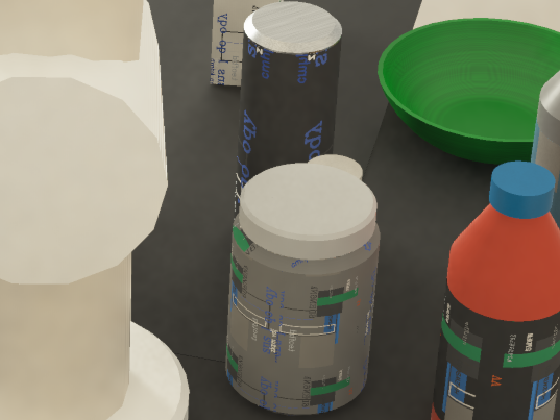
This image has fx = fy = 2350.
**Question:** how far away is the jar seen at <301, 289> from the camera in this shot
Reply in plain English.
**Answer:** Depth: 1150 mm.

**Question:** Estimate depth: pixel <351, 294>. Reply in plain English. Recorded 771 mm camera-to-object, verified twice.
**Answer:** It's 771 mm away.

